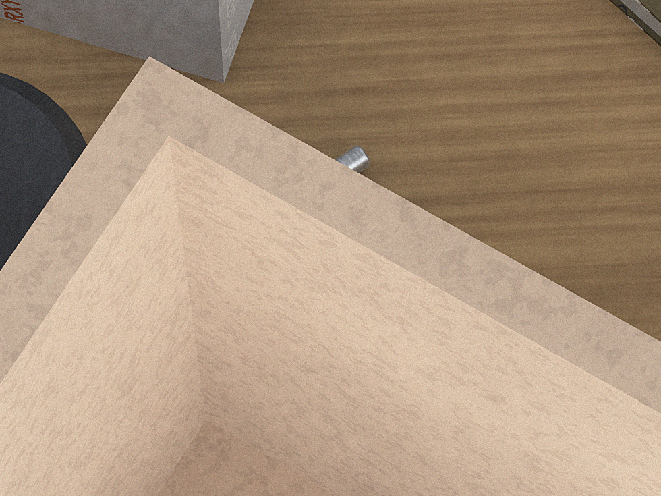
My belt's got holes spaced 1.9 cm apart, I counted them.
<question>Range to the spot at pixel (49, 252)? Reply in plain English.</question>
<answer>Roughly 36.1 cm from the viewpoint.</answer>
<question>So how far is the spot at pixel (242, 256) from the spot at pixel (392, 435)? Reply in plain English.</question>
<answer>About 6.5 cm.</answer>
